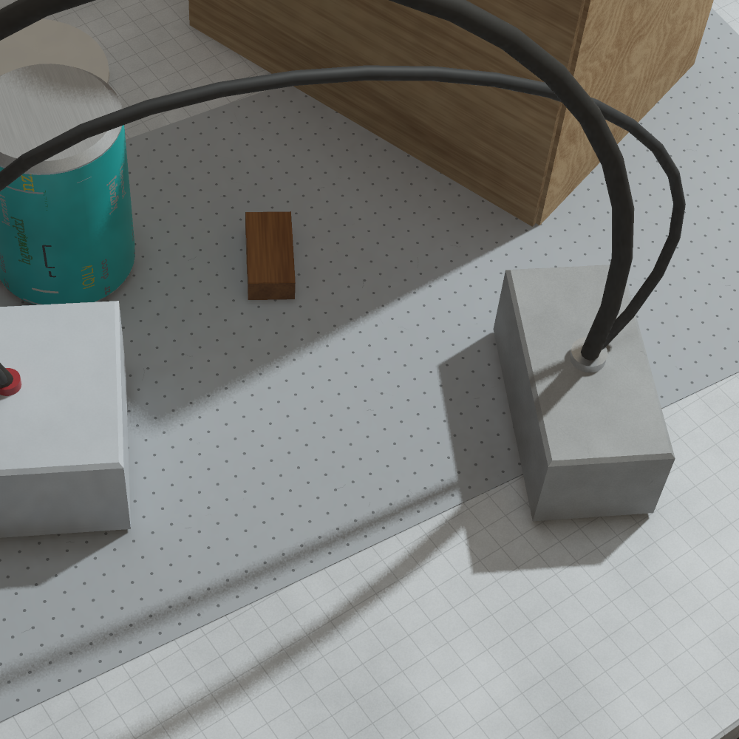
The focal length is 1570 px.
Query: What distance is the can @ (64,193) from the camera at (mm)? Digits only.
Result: 746
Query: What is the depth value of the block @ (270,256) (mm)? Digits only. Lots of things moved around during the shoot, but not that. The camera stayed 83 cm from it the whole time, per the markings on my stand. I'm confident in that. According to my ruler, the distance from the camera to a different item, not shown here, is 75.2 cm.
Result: 830
